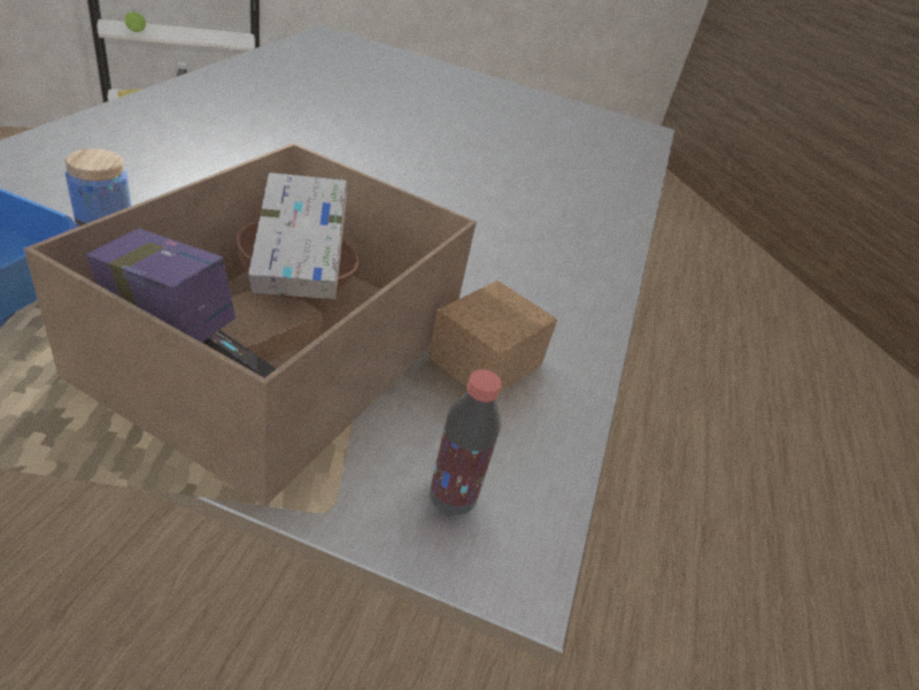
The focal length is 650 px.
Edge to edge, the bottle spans 5.2 centimeters.
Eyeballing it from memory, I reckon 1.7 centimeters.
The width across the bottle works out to 5.2 centimeters.
